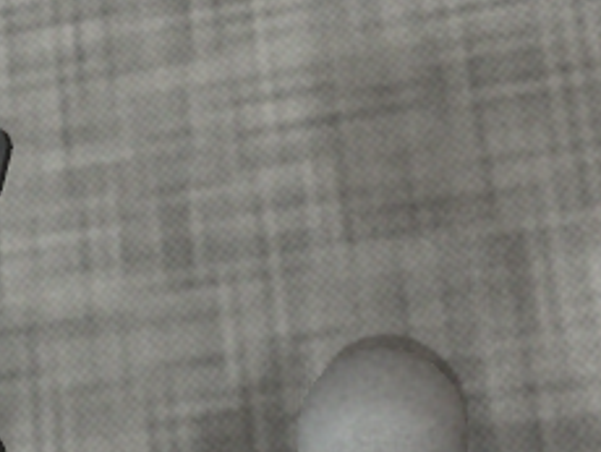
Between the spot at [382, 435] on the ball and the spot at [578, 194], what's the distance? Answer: 8 centimeters
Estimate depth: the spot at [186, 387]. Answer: 30.6 centimeters
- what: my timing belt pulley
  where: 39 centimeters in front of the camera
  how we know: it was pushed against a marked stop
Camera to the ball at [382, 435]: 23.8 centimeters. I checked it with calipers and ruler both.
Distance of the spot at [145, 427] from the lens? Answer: 29.1 centimeters
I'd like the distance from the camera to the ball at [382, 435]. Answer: 23.8 centimeters
